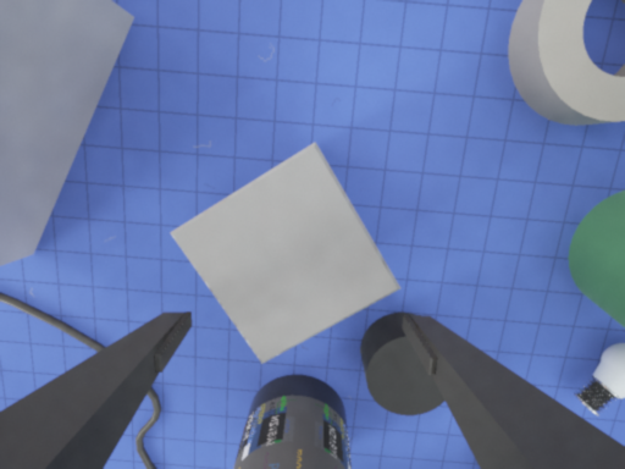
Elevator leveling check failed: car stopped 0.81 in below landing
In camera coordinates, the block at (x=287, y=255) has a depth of 4.1 in.
